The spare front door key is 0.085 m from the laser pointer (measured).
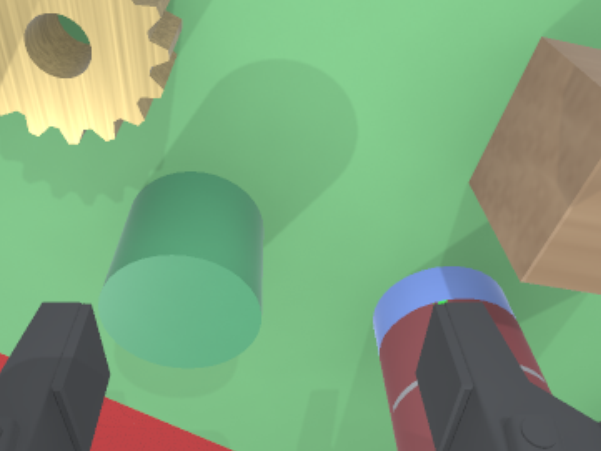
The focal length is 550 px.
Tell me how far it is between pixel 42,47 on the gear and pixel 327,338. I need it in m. The direct distance between pixel 42,47 on the gear and pixel 327,338 works out to 0.134 m.
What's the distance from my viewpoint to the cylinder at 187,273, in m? The z-distance from the camera to the cylinder at 187,273 is 0.131 m.
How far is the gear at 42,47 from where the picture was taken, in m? Seen from the camera, the gear at 42,47 lies at a depth of 0.119 m.
